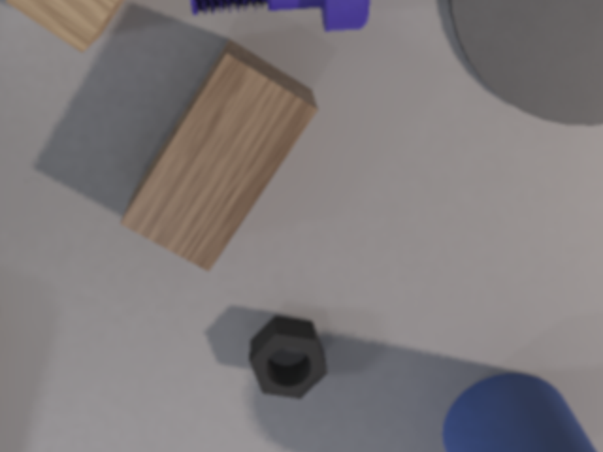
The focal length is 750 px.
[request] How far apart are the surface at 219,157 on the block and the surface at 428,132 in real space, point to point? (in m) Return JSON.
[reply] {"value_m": 0.077}
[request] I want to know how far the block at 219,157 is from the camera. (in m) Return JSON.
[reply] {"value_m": 0.239}
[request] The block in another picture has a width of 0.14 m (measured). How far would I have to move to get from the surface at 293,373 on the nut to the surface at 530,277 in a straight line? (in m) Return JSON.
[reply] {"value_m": 0.098}
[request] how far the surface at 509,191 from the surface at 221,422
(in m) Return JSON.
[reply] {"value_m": 0.145}
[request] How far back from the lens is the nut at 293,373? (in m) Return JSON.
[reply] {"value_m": 0.297}
